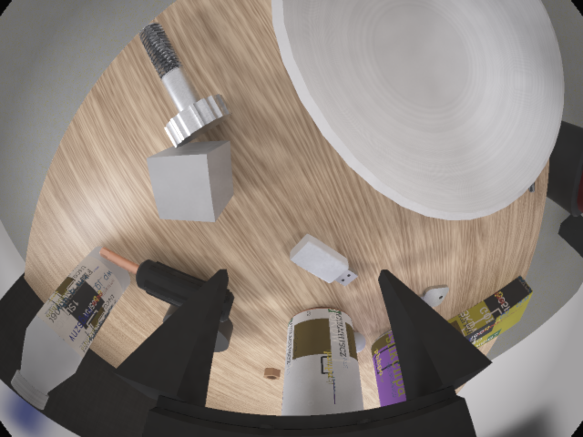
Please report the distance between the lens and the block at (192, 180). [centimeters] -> 8.1 cm.
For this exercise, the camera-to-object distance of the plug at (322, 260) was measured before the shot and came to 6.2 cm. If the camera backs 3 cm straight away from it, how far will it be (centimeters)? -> 9.2 cm.
